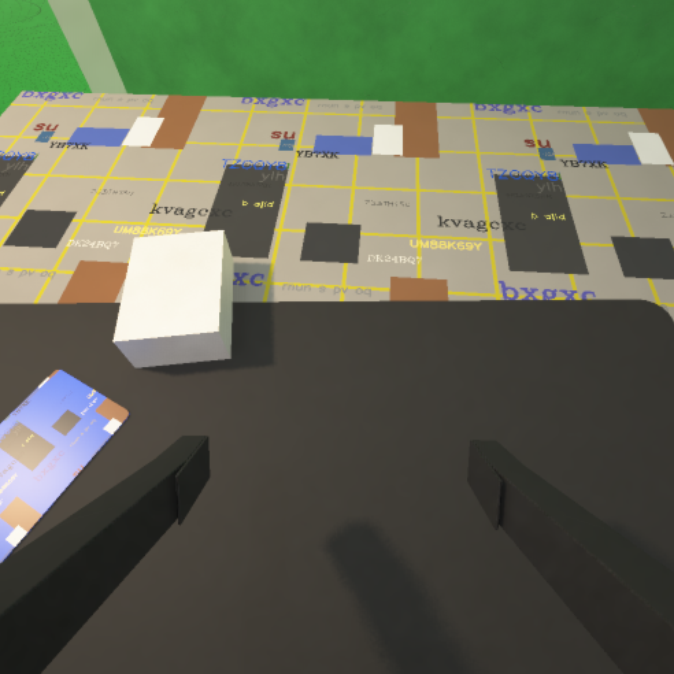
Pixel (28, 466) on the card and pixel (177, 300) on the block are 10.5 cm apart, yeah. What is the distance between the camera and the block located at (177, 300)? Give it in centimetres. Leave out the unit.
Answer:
23.1
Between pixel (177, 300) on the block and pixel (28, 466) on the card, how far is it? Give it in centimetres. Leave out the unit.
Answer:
10.5
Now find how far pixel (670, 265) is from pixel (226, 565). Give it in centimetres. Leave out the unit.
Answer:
30.2
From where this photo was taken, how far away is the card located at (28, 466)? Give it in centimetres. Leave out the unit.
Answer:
21.2
